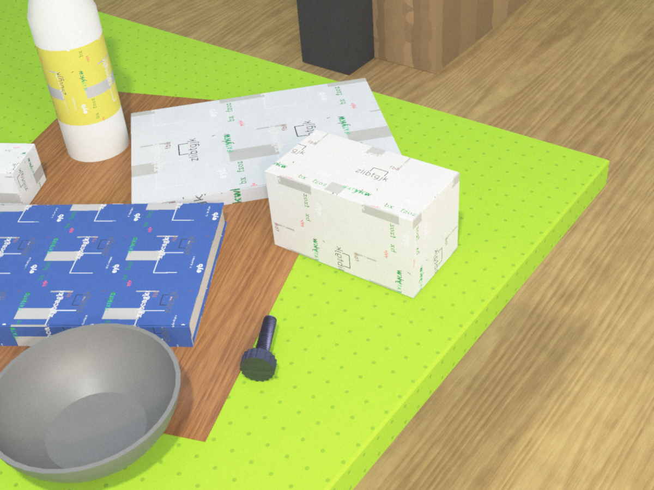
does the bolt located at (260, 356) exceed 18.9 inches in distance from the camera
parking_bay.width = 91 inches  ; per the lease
Yes.
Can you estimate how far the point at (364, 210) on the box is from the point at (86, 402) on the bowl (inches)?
Approximately 9.1 inches.
